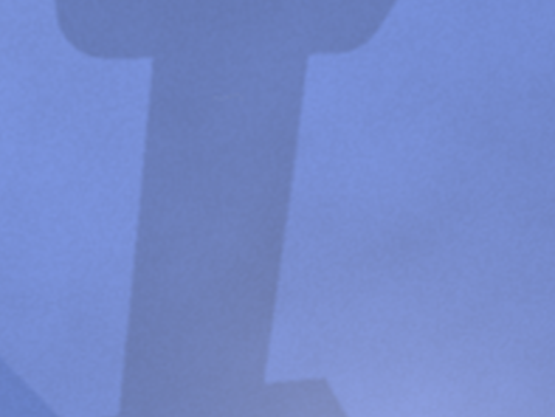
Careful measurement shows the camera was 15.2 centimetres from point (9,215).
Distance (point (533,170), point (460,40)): 2.4 centimetres
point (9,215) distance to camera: 15.2 centimetres
